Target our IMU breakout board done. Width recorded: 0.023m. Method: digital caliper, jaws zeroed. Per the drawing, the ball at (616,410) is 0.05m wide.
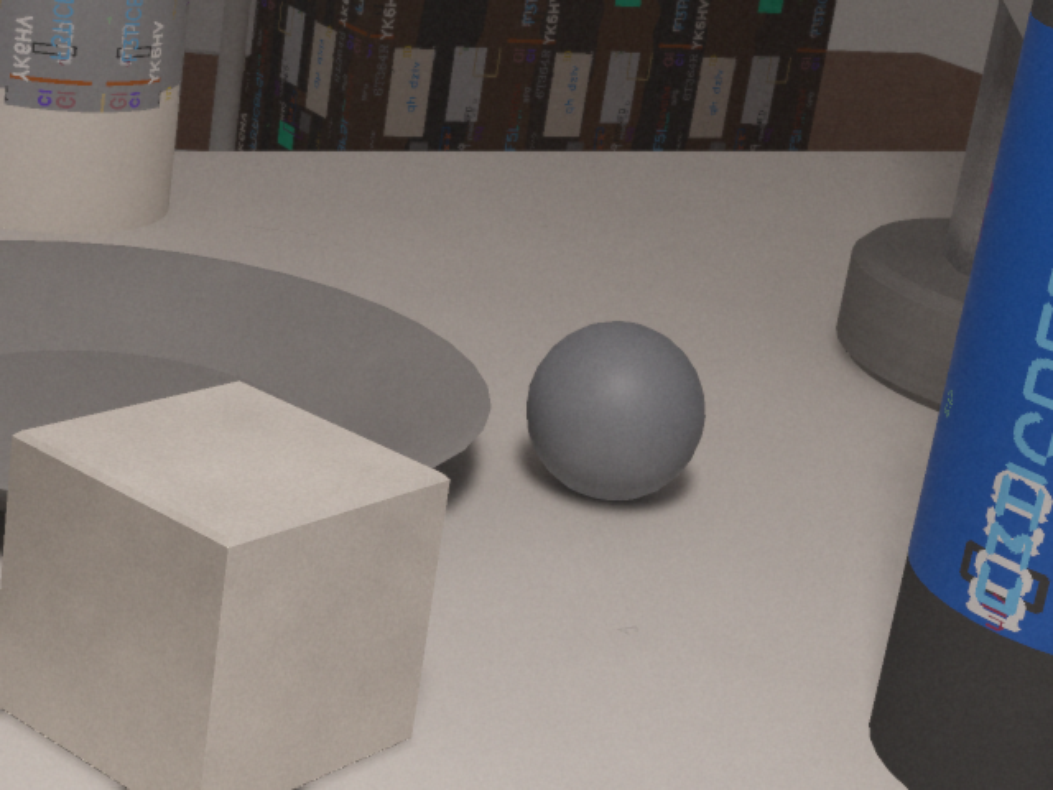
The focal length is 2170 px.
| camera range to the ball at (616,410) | 0.6m |
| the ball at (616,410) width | 0.05m |
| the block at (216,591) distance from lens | 0.41m |
